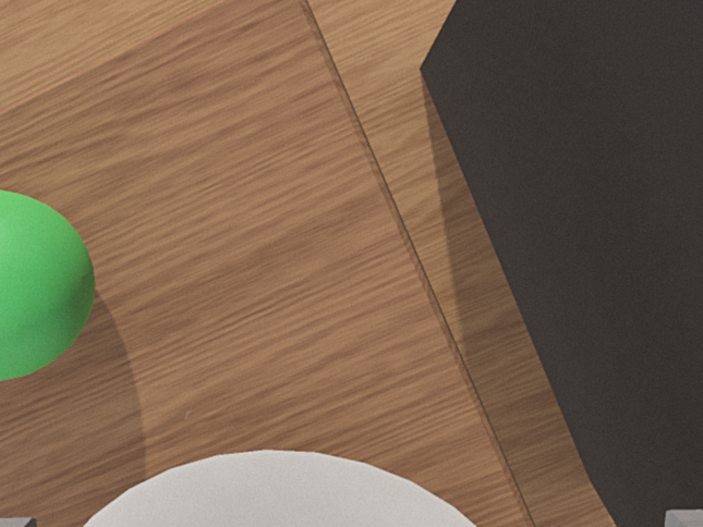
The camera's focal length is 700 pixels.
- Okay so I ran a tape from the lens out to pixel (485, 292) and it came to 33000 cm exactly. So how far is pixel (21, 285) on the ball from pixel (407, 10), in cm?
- 100.7 cm
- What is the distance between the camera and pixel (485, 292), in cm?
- 33000 cm can't be right. It looks like about 117.1 cm.
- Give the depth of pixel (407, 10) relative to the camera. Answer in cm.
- 109.4 cm
